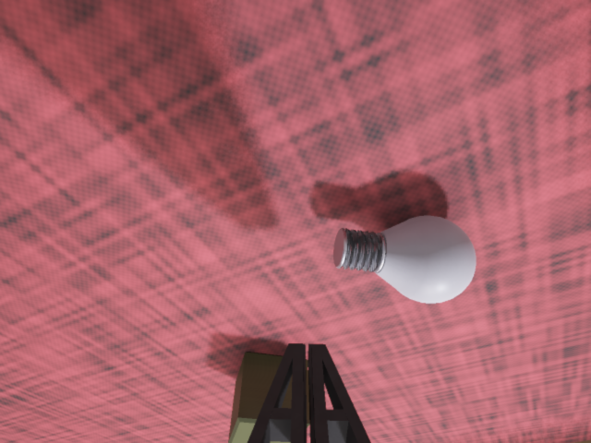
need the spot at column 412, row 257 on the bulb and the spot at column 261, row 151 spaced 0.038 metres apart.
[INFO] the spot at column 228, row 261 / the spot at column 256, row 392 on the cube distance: 0.074 metres
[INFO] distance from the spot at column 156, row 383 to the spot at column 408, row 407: 0.168 metres
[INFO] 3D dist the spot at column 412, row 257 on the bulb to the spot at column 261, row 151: 0.057 metres
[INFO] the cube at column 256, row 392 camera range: 0.167 metres
